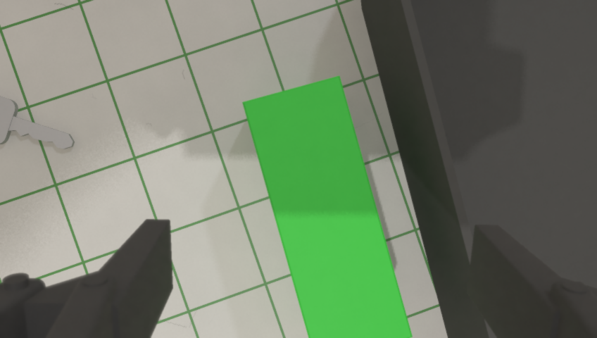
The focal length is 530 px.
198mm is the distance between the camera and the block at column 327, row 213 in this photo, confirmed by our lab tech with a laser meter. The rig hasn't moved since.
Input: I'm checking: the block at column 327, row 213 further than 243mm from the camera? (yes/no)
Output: no
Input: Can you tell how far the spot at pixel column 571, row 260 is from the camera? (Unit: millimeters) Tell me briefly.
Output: The camera is 252mm from the spot at pixel column 571, row 260.
